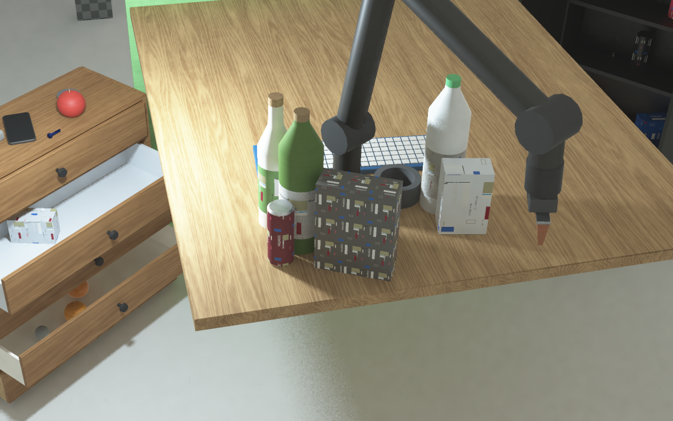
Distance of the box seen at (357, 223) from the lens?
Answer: roughly 1.9 m
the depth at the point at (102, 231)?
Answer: roughly 2.74 m
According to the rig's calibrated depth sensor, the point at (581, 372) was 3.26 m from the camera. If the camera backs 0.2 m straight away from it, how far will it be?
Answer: 3.46 m
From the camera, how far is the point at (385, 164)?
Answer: roughly 2.44 m
